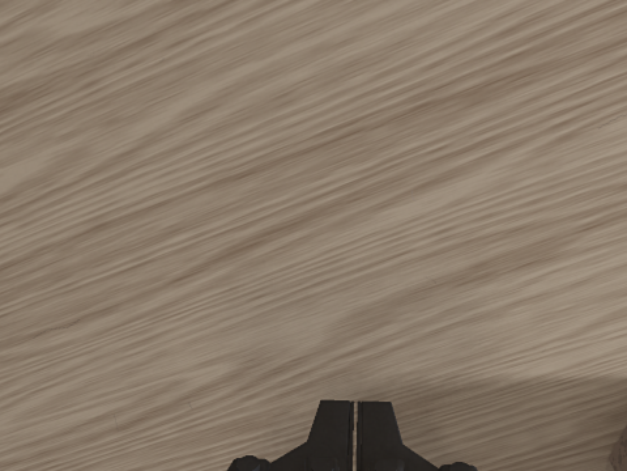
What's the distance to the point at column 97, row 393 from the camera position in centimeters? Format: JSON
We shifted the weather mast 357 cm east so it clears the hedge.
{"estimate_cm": 19.9}
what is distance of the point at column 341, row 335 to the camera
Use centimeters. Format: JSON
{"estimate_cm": 18.4}
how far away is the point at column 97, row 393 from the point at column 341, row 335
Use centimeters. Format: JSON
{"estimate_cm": 8.4}
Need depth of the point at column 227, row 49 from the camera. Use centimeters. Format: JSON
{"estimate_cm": 15.1}
